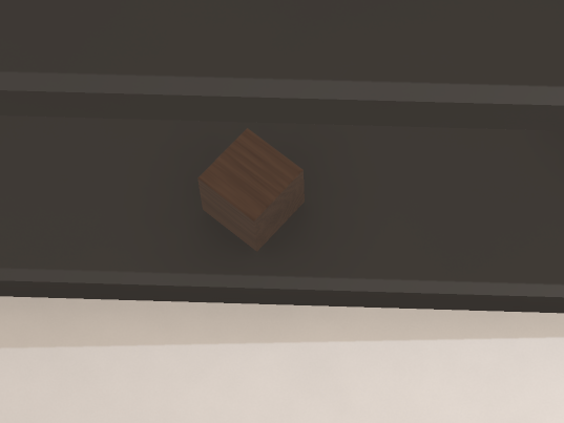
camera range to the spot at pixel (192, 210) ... 65cm.
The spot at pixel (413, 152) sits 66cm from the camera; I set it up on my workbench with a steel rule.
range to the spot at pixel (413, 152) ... 66cm.
